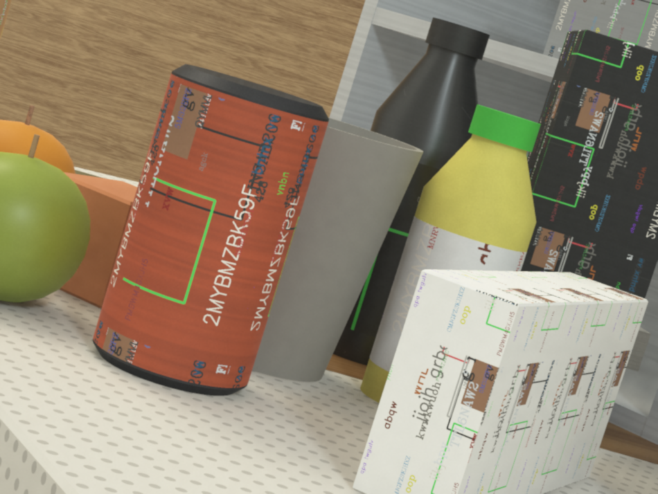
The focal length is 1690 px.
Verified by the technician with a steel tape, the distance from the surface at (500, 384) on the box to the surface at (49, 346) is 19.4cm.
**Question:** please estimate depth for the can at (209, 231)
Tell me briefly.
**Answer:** Depth: 65.8cm.

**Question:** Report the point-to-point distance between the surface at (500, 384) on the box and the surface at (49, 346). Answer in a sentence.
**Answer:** No need to estimate: it's 19.4cm.

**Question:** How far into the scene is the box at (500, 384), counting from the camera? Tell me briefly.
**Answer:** 58.7cm.

